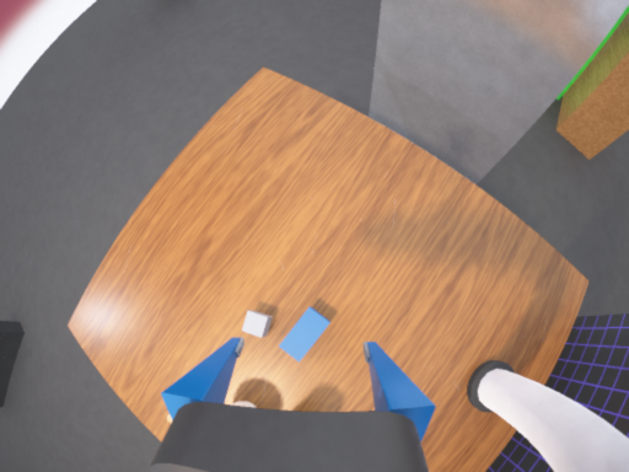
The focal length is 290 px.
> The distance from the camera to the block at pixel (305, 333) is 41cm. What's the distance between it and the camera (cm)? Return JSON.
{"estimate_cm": 41}
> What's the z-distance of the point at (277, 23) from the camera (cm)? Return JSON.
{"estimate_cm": 150.9}
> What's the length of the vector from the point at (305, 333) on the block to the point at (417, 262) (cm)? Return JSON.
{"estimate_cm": 21}
